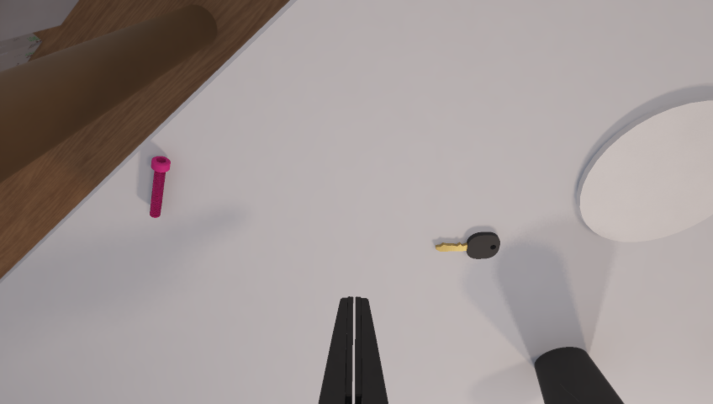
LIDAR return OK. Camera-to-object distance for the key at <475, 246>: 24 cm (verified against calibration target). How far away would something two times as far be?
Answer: It works out to 48 cm.
